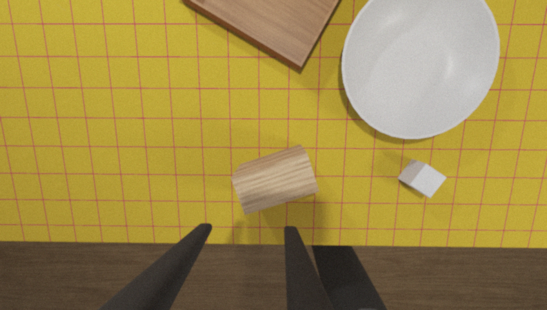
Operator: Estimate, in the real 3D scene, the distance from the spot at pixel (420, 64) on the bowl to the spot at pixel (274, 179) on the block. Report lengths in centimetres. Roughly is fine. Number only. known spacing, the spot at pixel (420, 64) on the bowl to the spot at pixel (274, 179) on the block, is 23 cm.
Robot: 23
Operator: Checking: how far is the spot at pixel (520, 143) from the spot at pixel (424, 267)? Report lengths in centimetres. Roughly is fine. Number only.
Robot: 127
